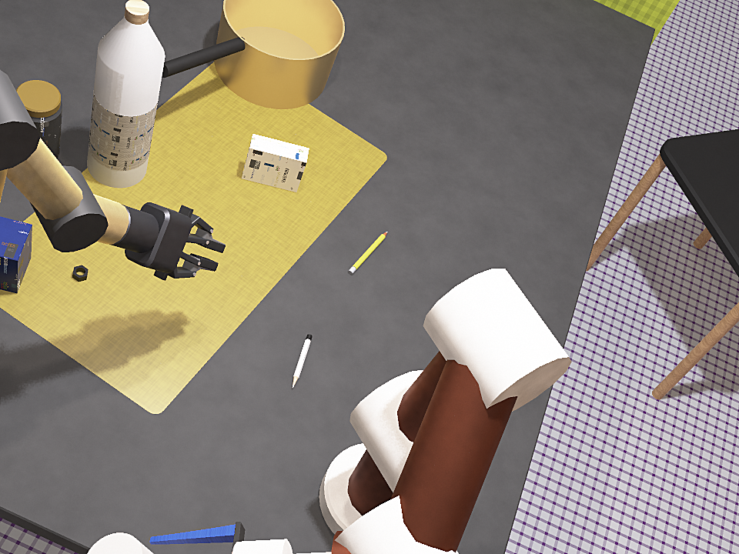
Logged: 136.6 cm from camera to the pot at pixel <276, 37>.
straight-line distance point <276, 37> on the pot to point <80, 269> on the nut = 44.3 cm
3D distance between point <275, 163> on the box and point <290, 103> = 13.1 cm
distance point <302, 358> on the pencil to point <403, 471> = 30.6 cm
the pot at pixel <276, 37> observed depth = 136.6 cm
